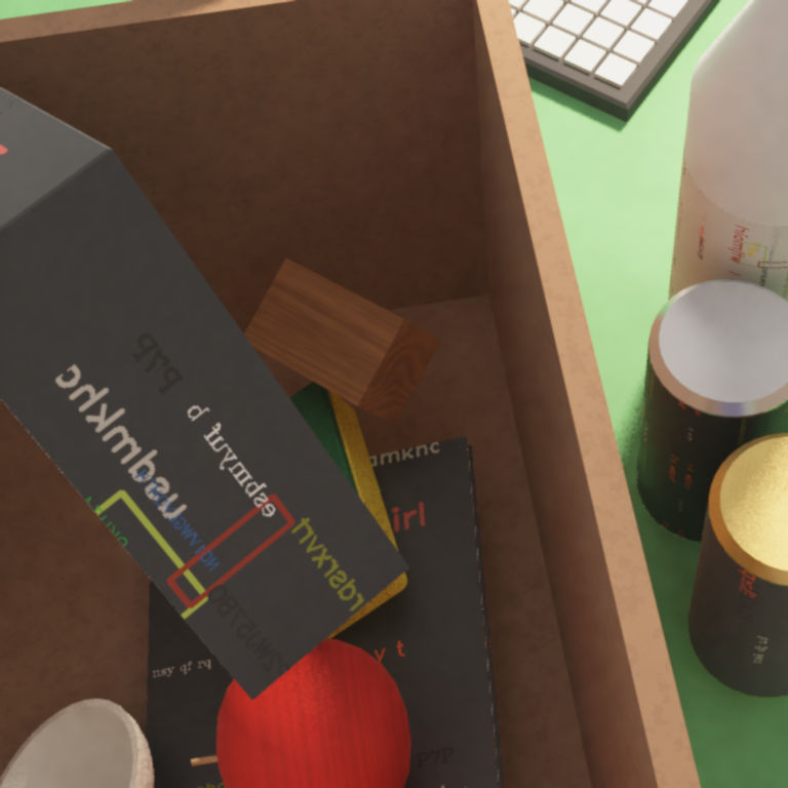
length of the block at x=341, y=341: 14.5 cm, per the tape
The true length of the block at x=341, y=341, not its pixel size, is 14.5 cm.
